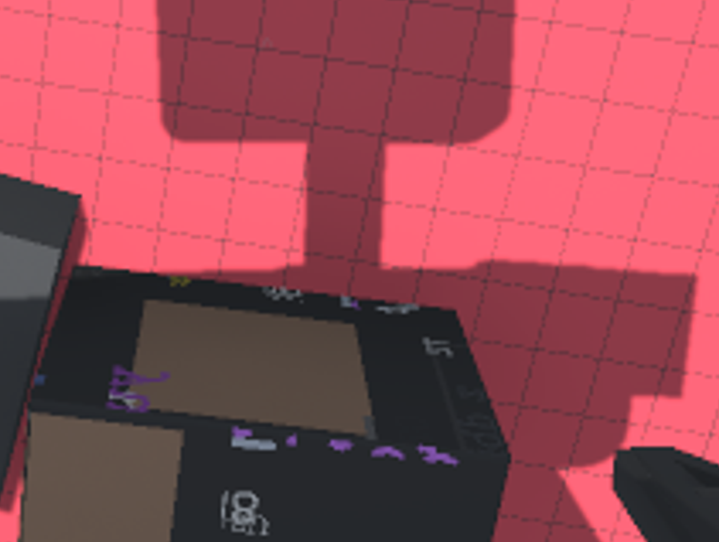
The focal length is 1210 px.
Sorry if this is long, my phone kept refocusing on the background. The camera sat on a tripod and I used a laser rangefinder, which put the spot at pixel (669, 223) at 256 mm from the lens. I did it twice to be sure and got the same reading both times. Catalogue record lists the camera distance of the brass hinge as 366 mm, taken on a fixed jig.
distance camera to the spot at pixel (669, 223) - 256 mm
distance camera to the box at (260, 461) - 203 mm
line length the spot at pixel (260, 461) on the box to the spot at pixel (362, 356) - 36 mm
